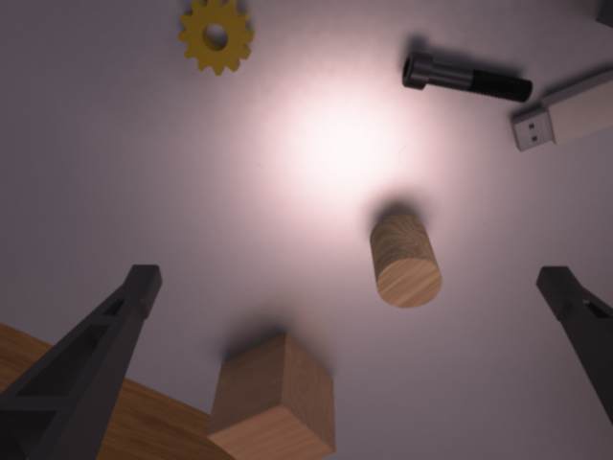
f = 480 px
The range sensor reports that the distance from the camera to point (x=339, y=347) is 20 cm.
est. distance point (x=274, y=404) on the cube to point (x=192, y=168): 9 cm
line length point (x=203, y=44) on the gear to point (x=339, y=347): 13 cm
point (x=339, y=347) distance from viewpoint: 20 cm
